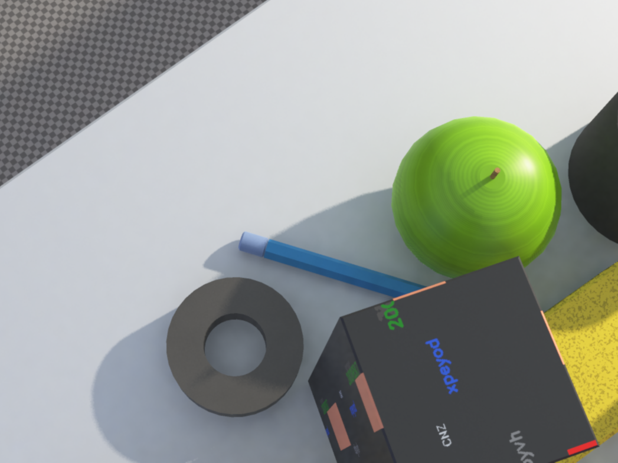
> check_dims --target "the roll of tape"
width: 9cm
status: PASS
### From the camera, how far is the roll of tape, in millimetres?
Roughly 693 mm

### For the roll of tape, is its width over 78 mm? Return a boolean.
True

